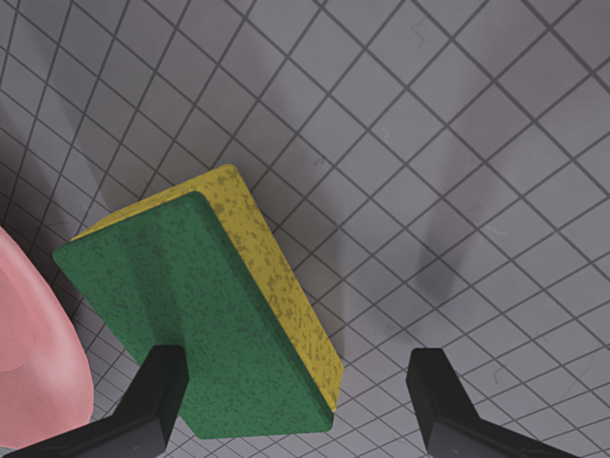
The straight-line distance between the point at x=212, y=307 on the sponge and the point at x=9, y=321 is 13.3cm.
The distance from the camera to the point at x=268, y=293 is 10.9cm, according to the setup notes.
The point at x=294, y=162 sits 10.9cm from the camera.
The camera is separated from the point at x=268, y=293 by 10.9cm.
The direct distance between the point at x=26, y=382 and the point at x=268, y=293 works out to 17cm.
